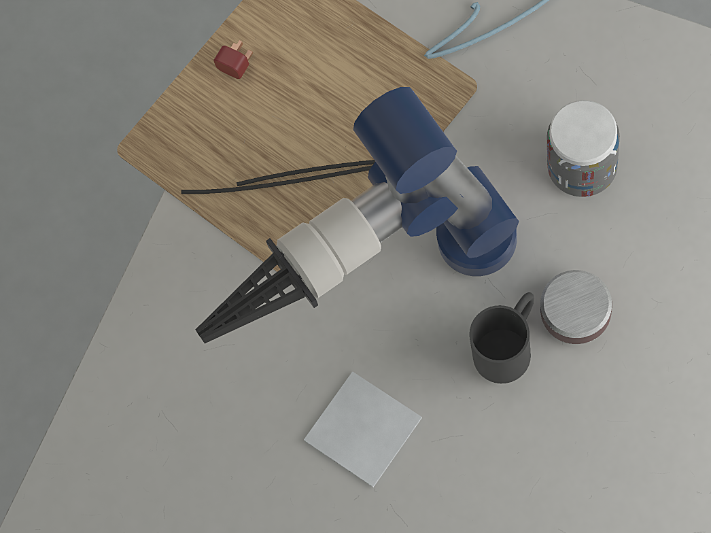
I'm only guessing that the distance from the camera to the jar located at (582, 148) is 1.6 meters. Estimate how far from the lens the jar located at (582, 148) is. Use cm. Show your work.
Physical span ≈ 8.4 cm
Endpoints: (547, 146), (618, 151)
Apparent span = √((618 − 547)² + (151 − 146)²) = 71 px
Focal length ≈ 1860 px
Distance = focal length × physical span / apparent span = 1860 × 8.4 / 71 = 220.1 cm
